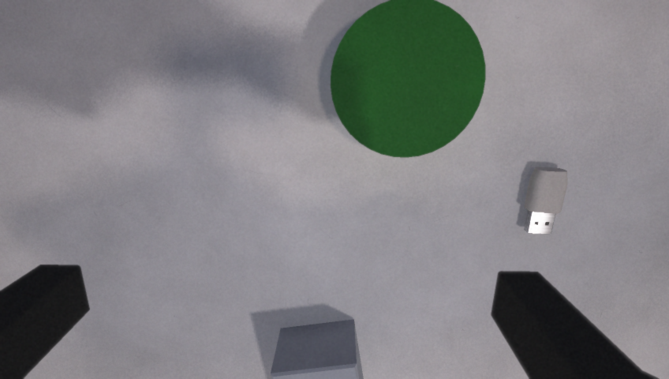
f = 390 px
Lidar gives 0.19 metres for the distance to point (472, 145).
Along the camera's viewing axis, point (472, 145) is 0.19 metres out.
